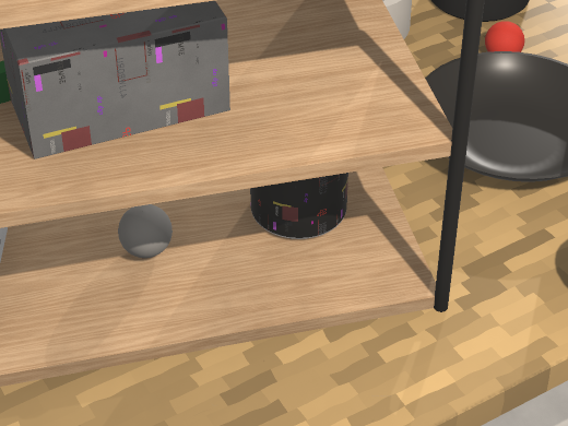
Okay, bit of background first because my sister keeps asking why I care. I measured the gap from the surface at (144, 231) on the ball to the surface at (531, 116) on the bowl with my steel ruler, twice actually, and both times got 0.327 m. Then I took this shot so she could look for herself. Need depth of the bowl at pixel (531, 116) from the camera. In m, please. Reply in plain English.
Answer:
0.97 m from the camera.
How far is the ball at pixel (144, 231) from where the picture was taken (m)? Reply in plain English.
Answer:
0.823 m.
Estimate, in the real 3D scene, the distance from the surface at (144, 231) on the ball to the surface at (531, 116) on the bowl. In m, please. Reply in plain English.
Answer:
Straight line: 0.327 m.
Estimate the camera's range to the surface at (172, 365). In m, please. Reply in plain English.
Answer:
Depth: 0.794 m.
